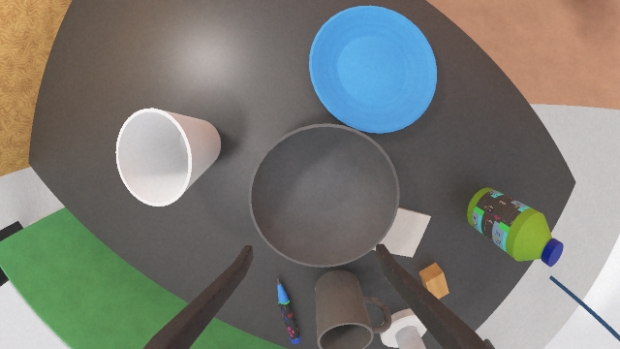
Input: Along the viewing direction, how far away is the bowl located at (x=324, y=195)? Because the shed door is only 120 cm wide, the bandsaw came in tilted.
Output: 30 cm.
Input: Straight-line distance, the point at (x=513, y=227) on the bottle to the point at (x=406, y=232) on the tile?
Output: 15 cm.
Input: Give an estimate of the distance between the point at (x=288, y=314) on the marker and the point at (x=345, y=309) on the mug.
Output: 12 cm.
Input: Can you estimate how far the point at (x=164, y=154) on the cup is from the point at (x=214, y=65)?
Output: 12 cm.
